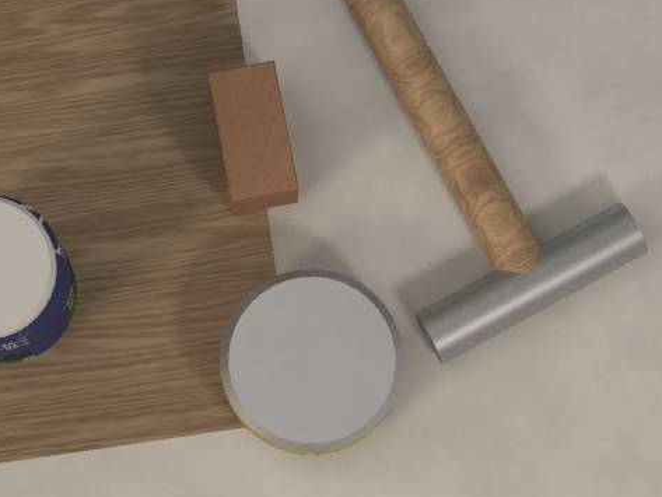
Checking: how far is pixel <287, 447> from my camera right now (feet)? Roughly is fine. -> Pixel <287, 447> is at a depth of 5 feet.
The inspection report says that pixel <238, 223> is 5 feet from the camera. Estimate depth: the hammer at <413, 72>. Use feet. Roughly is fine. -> Seen from the camera, the hammer at <413, 72> lies at a depth of 5 feet.
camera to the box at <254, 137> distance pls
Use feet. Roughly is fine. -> The depth of the box at <254, 137> is 5 feet.
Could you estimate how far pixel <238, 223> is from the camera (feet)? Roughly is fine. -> The scene depth at pixel <238, 223> is 5 feet.
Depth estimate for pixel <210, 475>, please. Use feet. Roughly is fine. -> The camera sees pixel <210, 475> at a depth of 5 feet.
